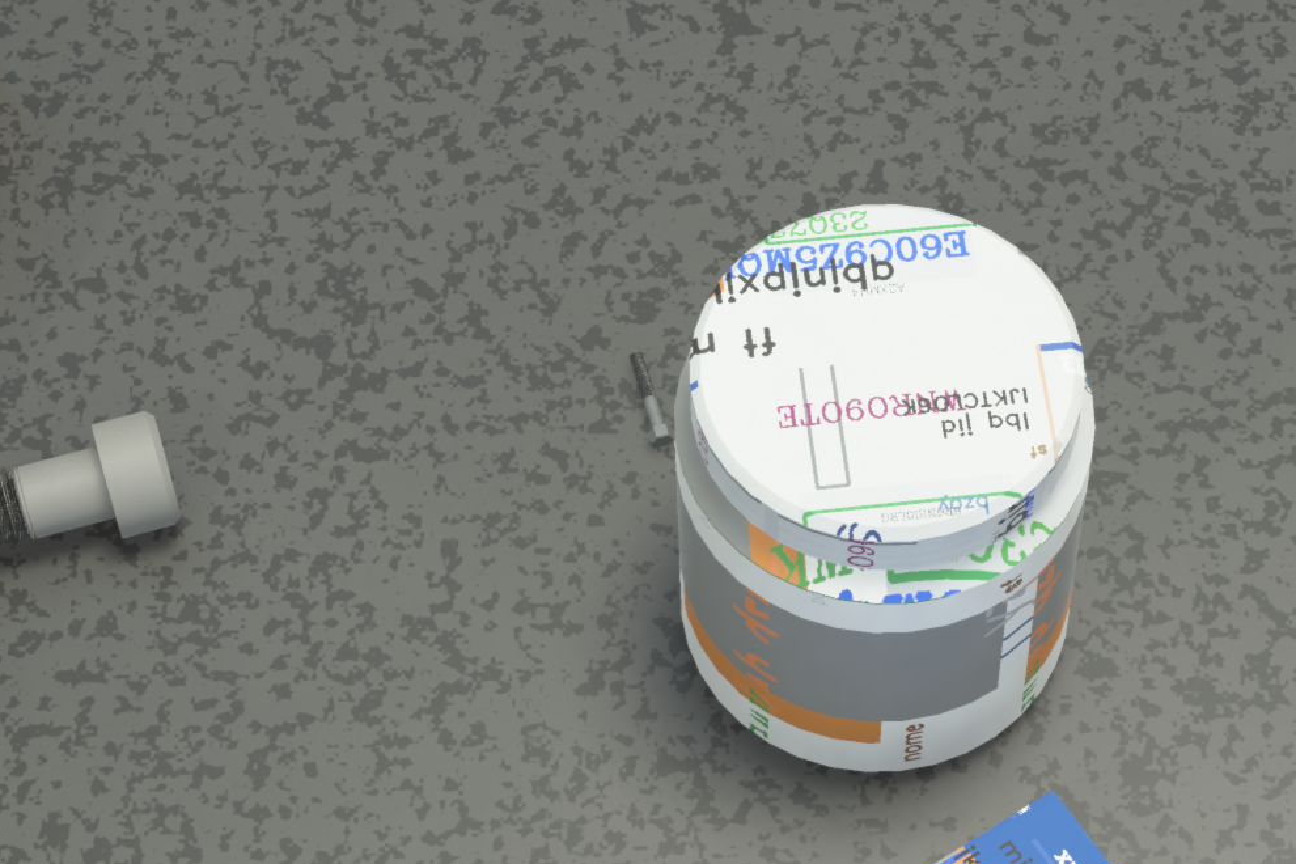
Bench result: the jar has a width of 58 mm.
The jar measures 58 mm across.
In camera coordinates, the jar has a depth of 537 mm.
